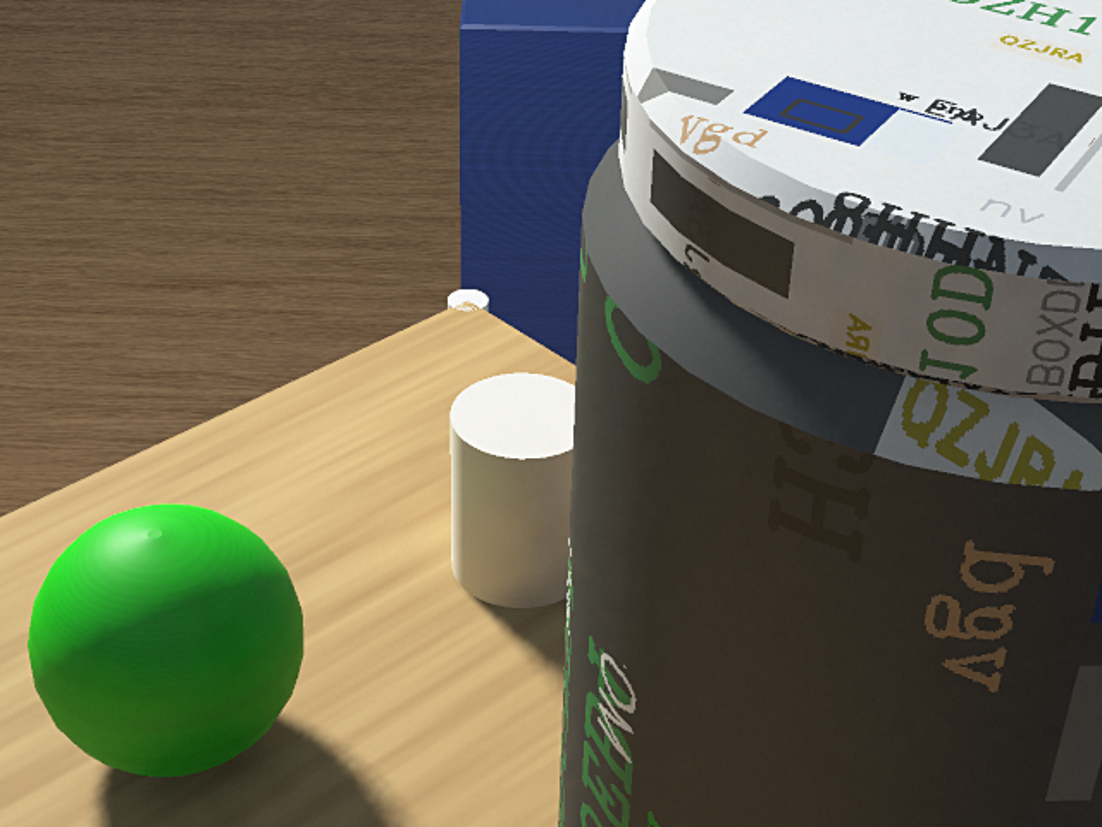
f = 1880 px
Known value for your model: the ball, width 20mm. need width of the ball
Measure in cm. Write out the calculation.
True size = 2.0 cm, as given
There's nothing to calculate: the width is 2.0 cm.
